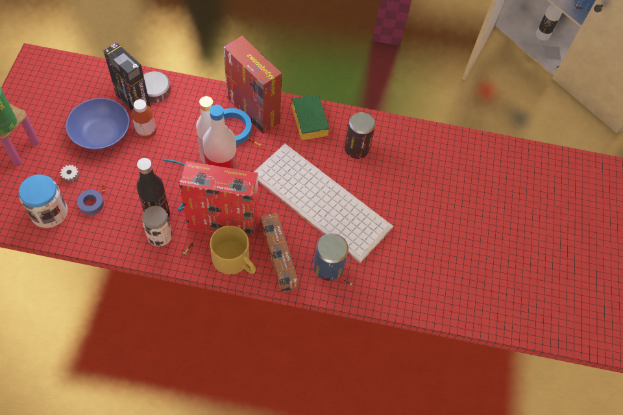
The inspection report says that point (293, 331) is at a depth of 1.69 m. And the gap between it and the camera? 1.69 m.
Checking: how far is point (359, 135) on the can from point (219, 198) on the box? 0.3 m.
